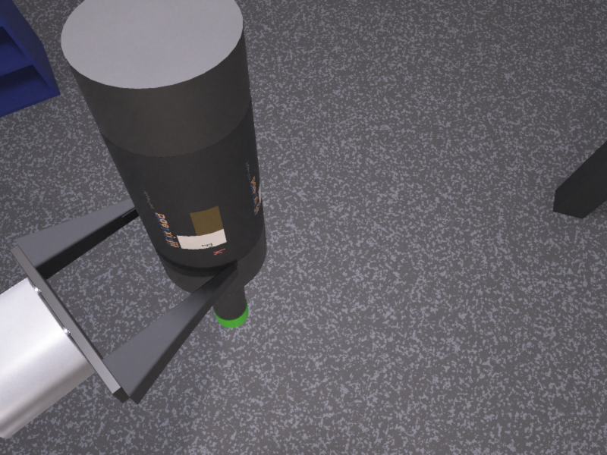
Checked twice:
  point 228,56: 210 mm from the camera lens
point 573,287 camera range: 1315 mm
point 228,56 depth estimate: 210 mm
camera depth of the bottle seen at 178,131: 221 mm
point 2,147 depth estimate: 1492 mm
